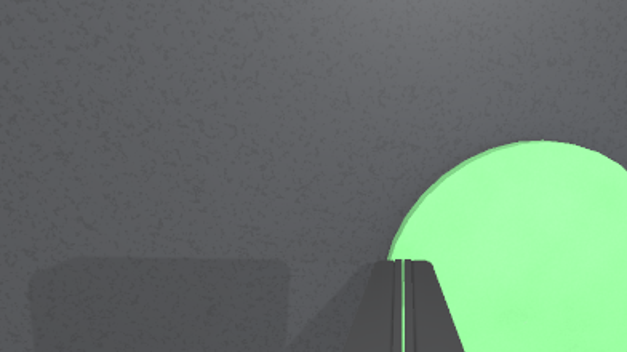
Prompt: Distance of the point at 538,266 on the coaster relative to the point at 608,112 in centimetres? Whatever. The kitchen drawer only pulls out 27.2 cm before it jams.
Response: About 4.8 cm.

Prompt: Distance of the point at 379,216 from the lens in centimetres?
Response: About 12.7 cm.

